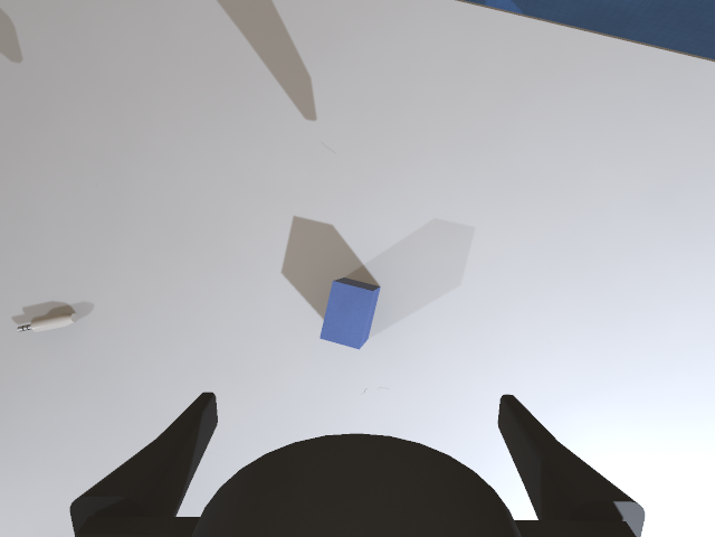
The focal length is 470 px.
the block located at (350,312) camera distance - 239 millimeters
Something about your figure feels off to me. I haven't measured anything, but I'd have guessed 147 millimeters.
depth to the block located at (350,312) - 239 millimeters
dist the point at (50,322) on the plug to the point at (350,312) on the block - 199 millimeters
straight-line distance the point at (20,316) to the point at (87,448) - 98 millimeters
